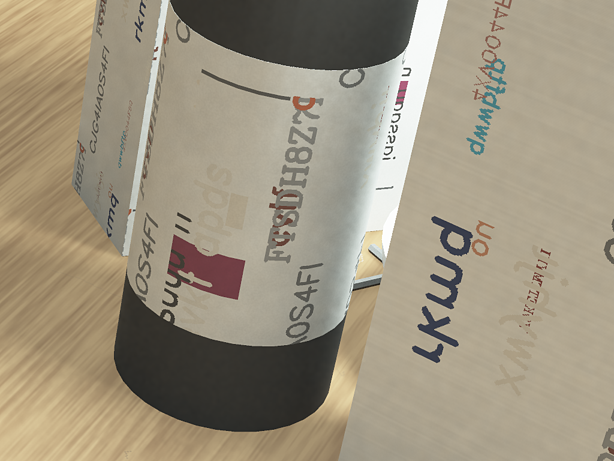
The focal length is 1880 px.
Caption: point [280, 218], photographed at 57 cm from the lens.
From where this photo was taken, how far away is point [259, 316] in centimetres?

58.8 cm

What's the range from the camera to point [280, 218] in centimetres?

57 cm

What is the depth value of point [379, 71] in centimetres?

55.8 cm

